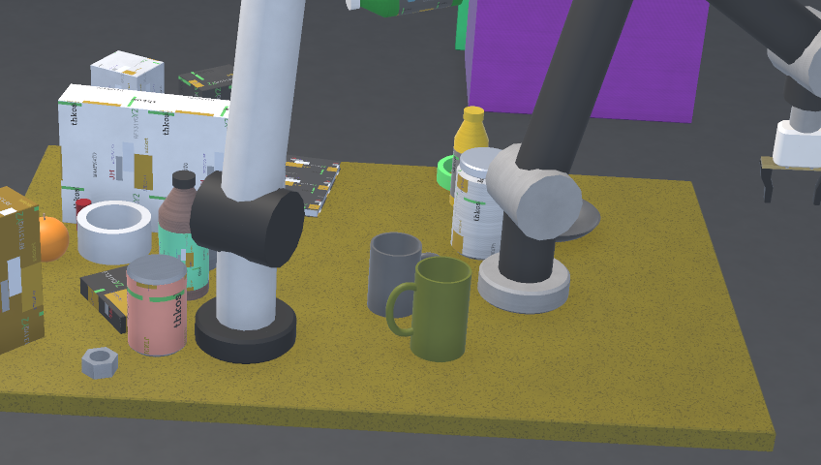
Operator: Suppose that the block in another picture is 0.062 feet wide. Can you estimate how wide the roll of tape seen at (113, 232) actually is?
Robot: 0.3 feet.
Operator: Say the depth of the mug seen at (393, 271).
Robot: 7.2 feet.
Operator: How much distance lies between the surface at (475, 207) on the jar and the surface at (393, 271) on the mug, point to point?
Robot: 0.7 feet.
